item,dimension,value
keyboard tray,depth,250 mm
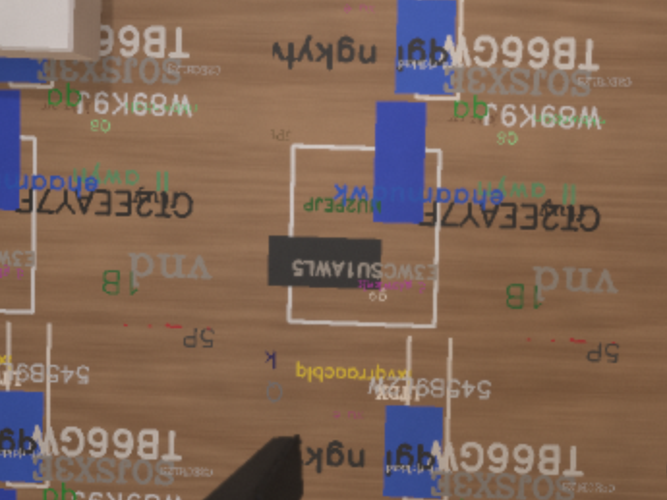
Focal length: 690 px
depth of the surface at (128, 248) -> About 286 mm from the camera.
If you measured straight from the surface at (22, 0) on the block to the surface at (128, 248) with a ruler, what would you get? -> roughly 96 mm
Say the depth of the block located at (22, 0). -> Roughly 260 mm from the viewpoint.
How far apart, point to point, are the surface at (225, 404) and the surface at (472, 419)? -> Around 97 mm.
